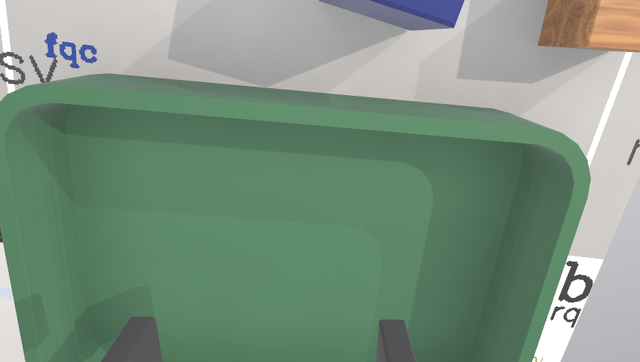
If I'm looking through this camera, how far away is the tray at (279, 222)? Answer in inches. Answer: ~9 inches
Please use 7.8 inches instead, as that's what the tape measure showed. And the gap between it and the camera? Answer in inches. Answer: 7.8 inches
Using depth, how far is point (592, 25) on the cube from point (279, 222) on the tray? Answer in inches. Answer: ~5.9 inches
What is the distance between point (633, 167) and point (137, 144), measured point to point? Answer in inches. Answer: ~9.3 inches
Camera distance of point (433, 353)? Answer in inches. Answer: ~9 inches
